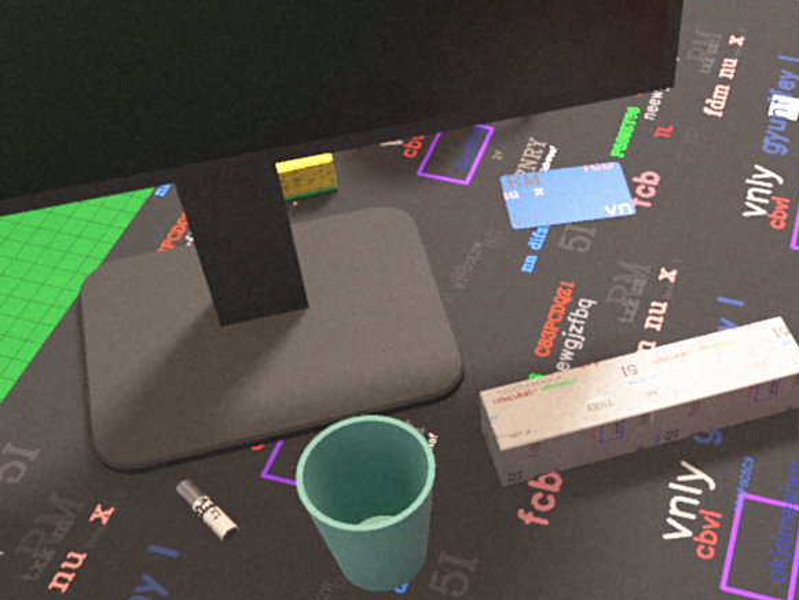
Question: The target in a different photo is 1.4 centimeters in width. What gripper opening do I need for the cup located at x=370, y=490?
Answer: ~6.4 centimeters.

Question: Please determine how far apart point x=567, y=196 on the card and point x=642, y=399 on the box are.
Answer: ~21.2 centimeters.

